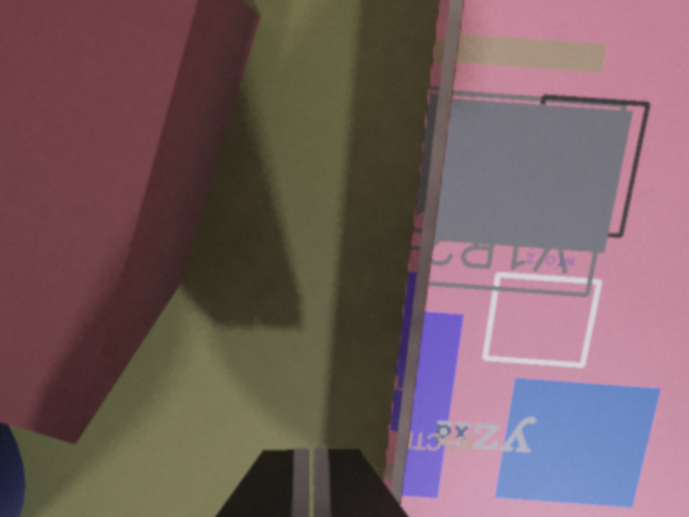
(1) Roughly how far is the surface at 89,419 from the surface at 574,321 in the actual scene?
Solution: 6.6 centimetres
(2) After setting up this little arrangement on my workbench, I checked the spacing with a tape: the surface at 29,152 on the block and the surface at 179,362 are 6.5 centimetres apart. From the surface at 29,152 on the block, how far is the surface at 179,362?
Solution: 6.5 centimetres
